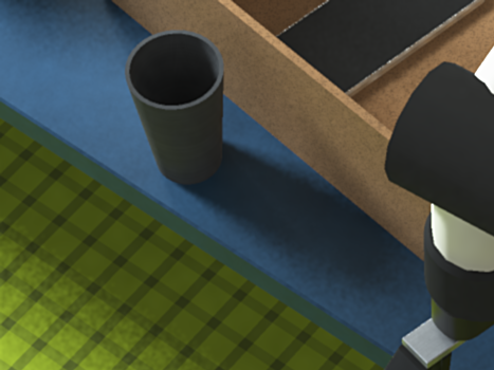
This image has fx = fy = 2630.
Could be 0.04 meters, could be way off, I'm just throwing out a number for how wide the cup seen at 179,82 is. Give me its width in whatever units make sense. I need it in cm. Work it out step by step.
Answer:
Distance ≈ 183.5 cm
Opposite edges: (140, 120), (223, 93)
Size in pixels = √((223 - 140)² + (120 - 93)²) = 87 px
True size = distance × size in pixels / focal length = 183.5 × 87 / 2630 = 6.1 cm
